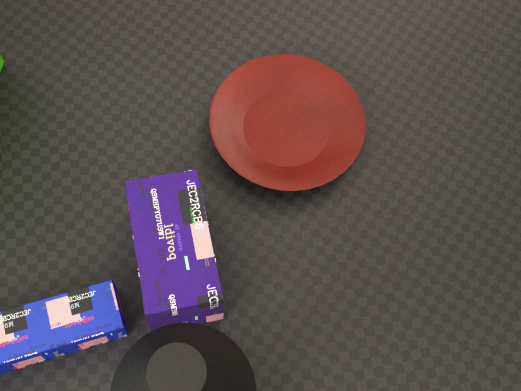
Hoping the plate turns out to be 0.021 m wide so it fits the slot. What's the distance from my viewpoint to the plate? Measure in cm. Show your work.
Real size ≈ 16.6 cm
Edges: (210, 107), (364, 137)
Apparent size = √((364 − 210)² + (137 − 107)²) = 157 px
Focal length ≈ 700 px
Distance = focal length × real size ÷ apparent size = 700 × 16.6 ÷ 157 = 74.0 cm
